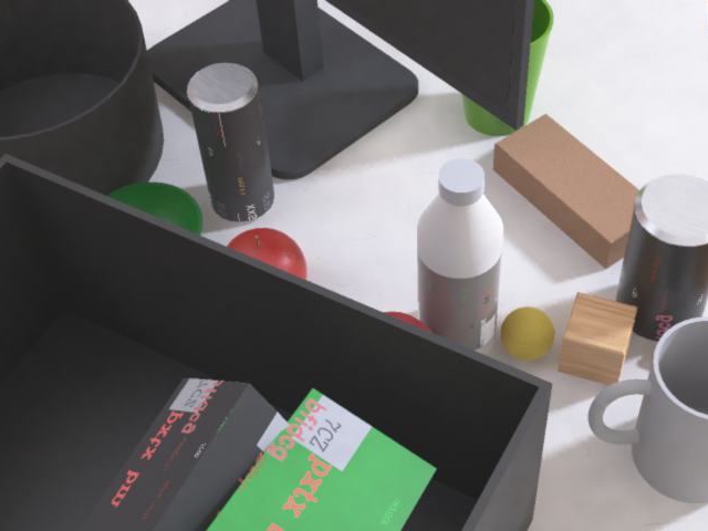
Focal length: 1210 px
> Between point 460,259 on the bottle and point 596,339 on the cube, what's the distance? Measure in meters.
Just about 0.127 m.
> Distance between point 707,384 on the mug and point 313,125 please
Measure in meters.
About 0.407 m, straight-line.
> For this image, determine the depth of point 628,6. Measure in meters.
It's 1.145 m away.
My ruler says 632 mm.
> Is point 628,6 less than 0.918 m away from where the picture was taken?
yes
